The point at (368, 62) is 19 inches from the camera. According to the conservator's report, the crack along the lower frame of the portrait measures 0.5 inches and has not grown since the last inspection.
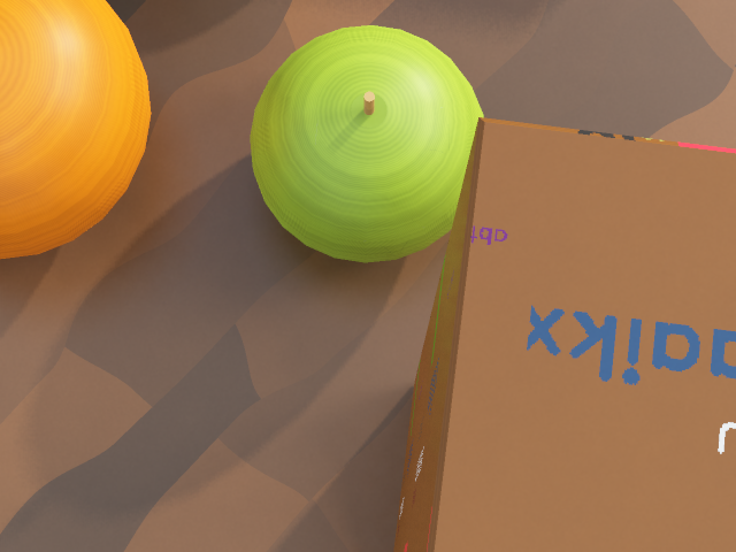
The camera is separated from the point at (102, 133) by 19 inches.
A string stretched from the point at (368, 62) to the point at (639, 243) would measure 10 inches.
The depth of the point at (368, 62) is 19 inches.
